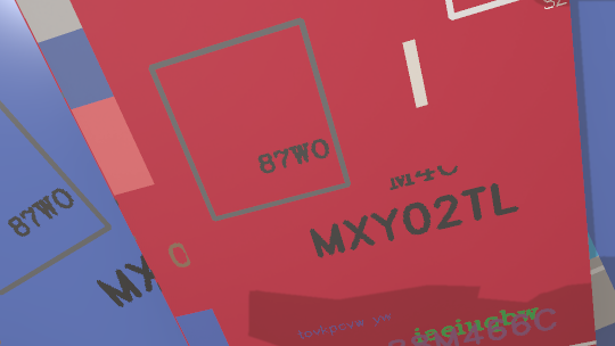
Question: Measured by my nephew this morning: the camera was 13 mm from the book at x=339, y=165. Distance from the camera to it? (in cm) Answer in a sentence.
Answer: I think there's been a mix-up: it looks like 13.3 centimeters, not 13 mm.

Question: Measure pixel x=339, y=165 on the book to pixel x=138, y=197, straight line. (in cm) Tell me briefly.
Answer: approx 5.7 centimeters

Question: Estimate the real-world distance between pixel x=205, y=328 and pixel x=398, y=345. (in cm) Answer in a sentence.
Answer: It's about 6.2 centimeters.

